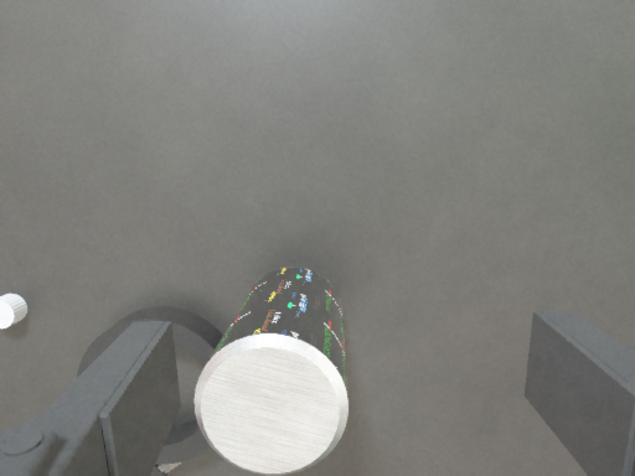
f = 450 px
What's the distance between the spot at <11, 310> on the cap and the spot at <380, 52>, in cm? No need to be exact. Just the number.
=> 29
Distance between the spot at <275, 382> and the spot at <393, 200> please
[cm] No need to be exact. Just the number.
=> 15
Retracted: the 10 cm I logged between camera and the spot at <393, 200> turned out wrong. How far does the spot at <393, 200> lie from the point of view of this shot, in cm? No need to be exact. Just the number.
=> 29
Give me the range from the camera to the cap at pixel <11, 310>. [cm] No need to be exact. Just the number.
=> 30
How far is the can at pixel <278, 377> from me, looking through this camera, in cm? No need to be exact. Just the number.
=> 19
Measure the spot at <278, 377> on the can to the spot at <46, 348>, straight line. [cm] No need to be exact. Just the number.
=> 22
